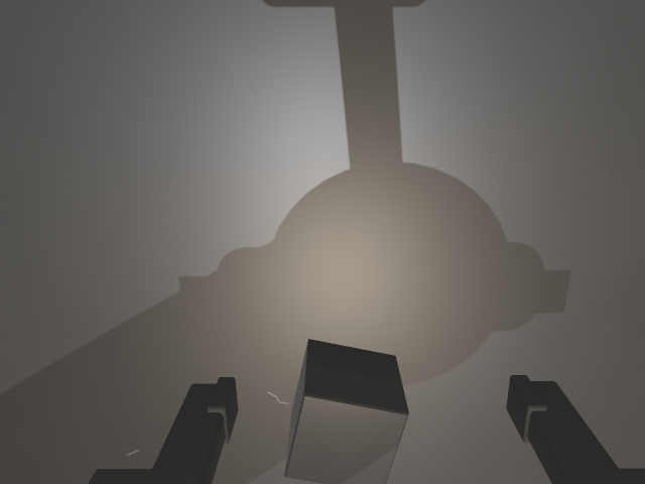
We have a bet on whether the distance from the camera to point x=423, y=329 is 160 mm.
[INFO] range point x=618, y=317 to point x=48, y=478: 286 mm
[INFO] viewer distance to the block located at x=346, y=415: 180 mm
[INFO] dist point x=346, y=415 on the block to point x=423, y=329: 56 mm
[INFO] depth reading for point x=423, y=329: 213 mm
